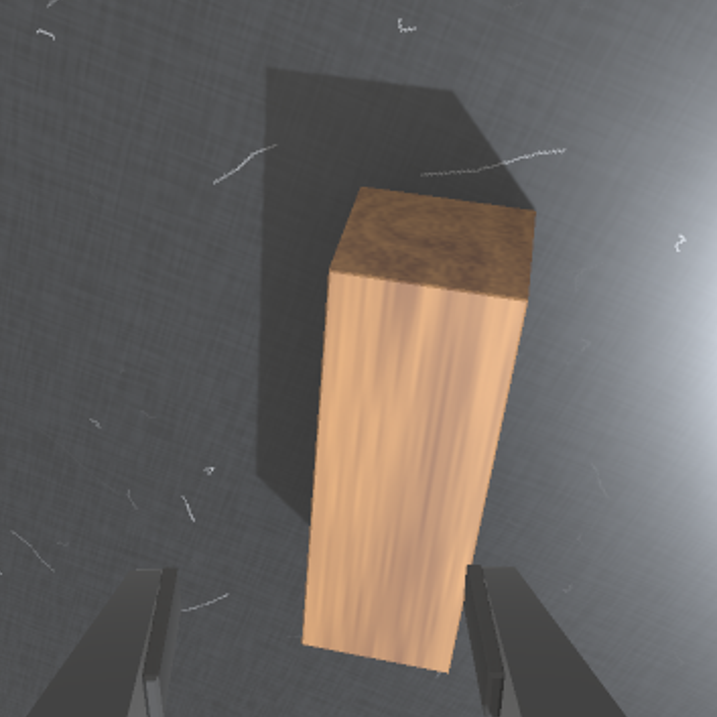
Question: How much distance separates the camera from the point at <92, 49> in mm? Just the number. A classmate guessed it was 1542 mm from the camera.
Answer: 225

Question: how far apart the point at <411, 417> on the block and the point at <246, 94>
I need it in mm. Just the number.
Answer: 76

